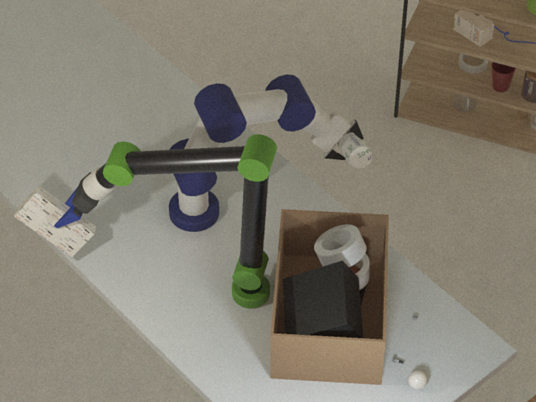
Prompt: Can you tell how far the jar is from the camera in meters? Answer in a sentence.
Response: It's about 3.85 meters away.

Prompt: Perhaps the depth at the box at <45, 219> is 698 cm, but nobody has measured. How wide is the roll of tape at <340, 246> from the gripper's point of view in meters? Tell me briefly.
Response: Approximately 0.11 meters.

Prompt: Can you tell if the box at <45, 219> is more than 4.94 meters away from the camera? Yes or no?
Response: No

